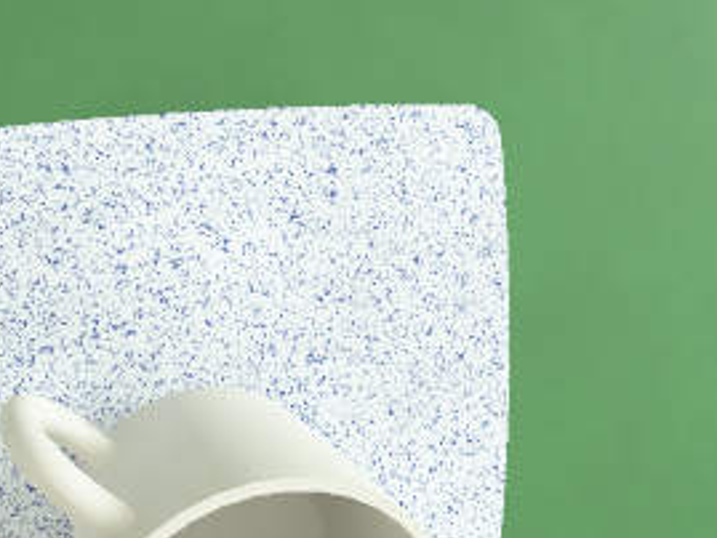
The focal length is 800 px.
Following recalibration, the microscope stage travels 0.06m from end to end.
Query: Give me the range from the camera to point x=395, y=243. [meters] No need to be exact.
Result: 0.27
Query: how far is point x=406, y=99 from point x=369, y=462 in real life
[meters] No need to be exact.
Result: 0.12
